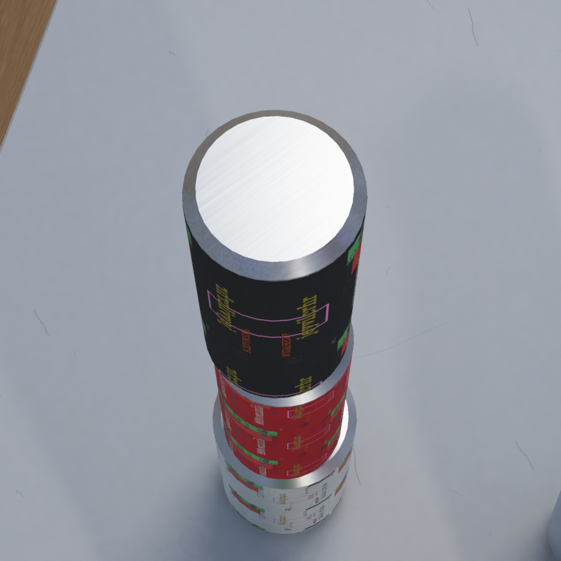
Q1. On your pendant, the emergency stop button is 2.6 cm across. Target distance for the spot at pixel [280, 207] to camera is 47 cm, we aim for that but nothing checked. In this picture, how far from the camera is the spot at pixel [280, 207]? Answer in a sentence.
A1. Seen from the camera, the spot at pixel [280, 207] lies at a depth of 41.7 cm.

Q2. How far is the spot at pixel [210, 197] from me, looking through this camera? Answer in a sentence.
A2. The spot at pixel [210, 197] is at a depth of 41.8 cm.

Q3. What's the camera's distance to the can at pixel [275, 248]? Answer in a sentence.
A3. The can at pixel [275, 248] is at a depth of 41.3 cm.

